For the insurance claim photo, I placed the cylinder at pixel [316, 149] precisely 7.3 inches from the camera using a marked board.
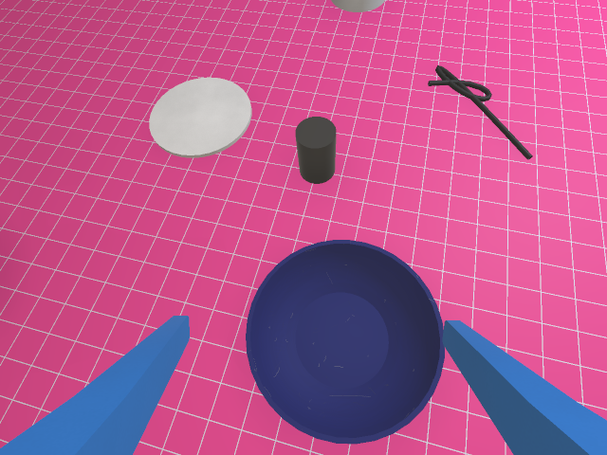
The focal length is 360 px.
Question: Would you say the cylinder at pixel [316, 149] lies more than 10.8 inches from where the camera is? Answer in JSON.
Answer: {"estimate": false}

